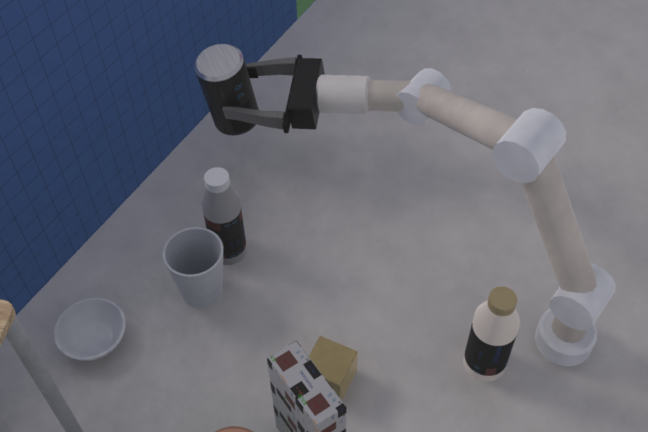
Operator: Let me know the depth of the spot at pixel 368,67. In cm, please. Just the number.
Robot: 133.9
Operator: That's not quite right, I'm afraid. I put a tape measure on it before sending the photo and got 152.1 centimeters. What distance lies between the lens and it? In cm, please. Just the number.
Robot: 152.1
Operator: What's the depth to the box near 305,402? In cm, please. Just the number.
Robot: 91.5
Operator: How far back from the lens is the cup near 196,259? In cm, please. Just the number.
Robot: 121.2
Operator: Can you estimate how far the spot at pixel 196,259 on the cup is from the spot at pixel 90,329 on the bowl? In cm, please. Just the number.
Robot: 17.9
